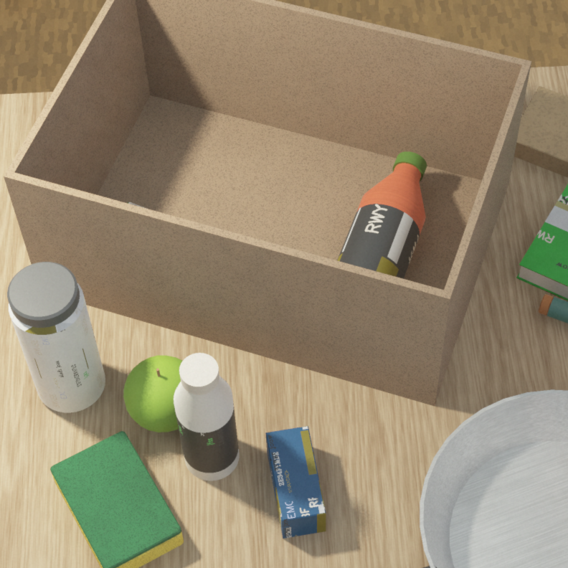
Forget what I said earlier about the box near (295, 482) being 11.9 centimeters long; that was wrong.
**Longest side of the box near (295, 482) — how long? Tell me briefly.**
8.8 centimeters.

